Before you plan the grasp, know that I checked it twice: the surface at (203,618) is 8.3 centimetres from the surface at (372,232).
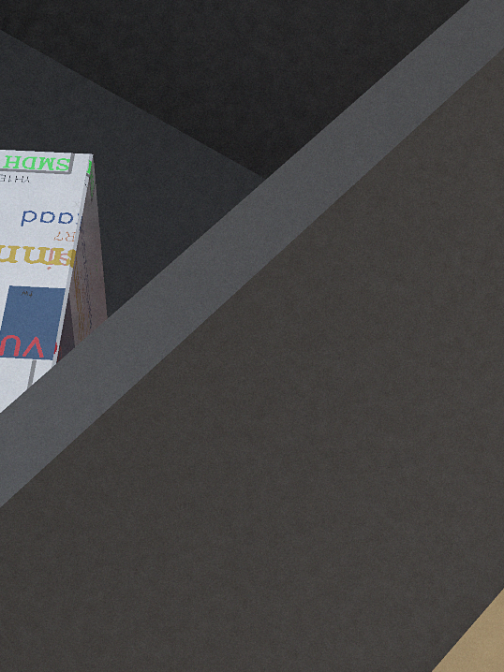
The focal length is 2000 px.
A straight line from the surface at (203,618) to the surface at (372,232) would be 8.3 centimetres long.
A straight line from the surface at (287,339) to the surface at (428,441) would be 9.6 centimetres long.
